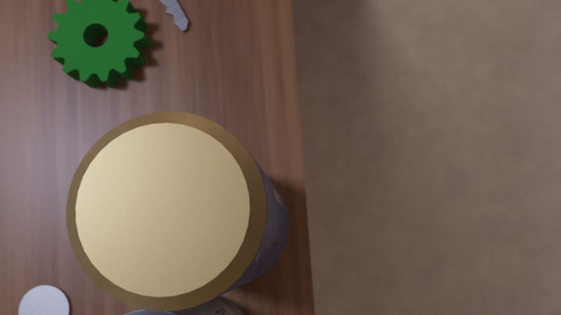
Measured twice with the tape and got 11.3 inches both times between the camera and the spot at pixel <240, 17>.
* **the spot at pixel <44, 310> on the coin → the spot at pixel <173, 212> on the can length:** 5.8 inches.
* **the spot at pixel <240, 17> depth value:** 11.3 inches.
